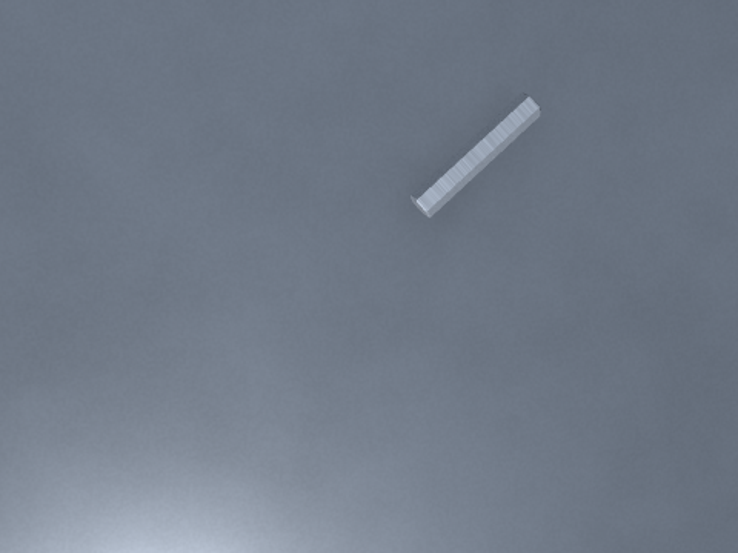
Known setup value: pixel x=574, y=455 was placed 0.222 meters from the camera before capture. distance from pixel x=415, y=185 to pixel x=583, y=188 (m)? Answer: 0.047 meters.
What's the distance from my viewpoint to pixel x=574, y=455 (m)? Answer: 0.222 meters.
